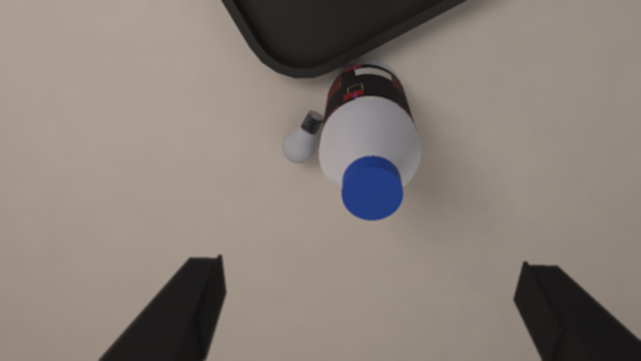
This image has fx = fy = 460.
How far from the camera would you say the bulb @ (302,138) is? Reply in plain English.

Maybe 354 mm.

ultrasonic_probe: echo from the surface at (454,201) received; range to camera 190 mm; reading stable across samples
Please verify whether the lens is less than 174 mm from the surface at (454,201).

no

